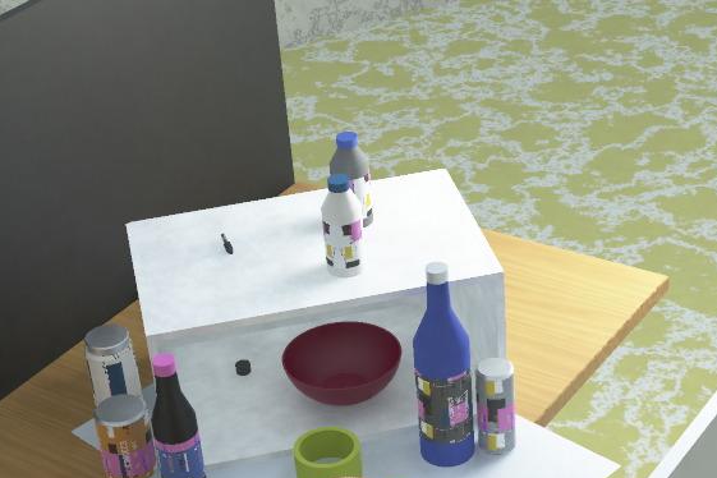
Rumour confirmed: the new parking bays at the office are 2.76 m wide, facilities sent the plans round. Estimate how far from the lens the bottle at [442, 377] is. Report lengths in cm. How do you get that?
Real size ≈ 7.3 cm
Endpoints: (414, 366), (469, 363)
Apparent size = √((469 − 414)² + (366 − 363)²) = 55 px
Focal length ≈ 1590 px
Depth = focal length × real size / apparent size = 1590 × 7.3 / 55 = 211.0 cm
